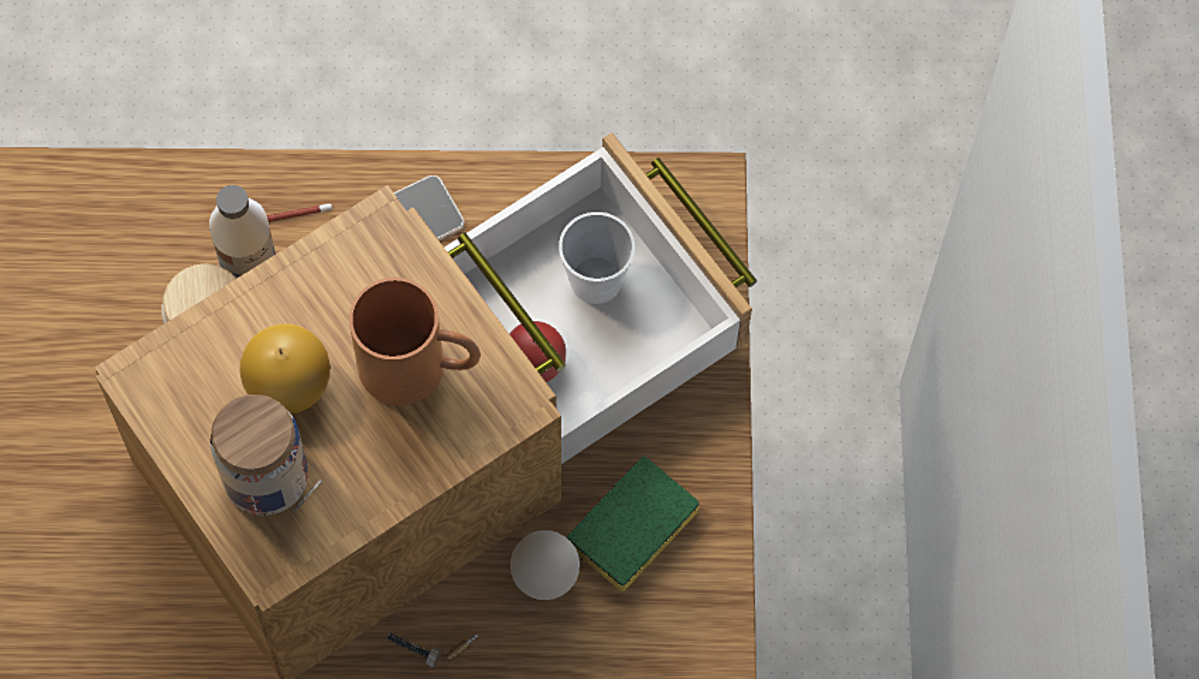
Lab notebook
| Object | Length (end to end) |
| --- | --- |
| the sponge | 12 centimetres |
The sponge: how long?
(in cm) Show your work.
True size ≈ 12.0 cm (your figure)
There's nothing to calculate: the length is 12.0 cm.
